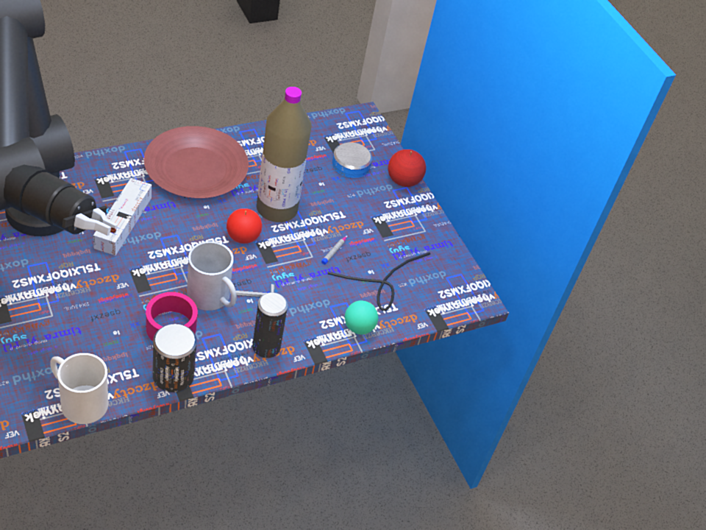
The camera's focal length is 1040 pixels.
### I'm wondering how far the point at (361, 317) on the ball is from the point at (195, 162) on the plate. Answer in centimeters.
55

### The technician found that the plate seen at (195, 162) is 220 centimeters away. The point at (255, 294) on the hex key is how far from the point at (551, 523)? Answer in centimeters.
111

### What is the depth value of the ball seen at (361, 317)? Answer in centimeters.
192

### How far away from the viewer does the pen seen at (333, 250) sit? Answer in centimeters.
209

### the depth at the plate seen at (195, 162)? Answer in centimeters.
220

